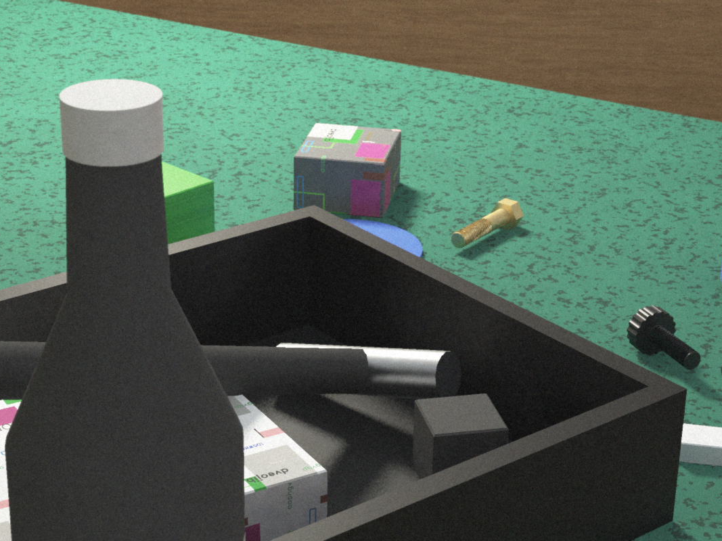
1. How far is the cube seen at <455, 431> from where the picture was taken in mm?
847mm
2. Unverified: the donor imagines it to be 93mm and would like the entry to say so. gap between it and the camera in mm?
847mm
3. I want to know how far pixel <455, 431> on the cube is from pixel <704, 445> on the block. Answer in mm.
147mm
